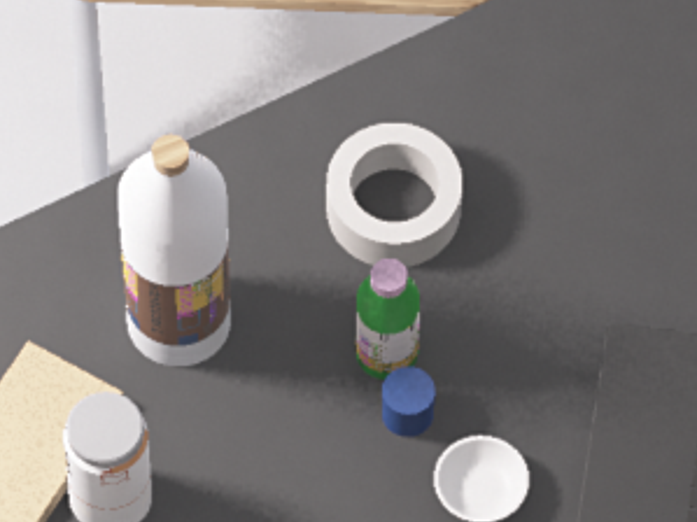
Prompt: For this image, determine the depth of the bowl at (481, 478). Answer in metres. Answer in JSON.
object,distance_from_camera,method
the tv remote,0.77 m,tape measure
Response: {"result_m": 4.67}

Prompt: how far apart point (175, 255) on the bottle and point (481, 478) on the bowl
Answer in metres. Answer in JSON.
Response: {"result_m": 0.34}

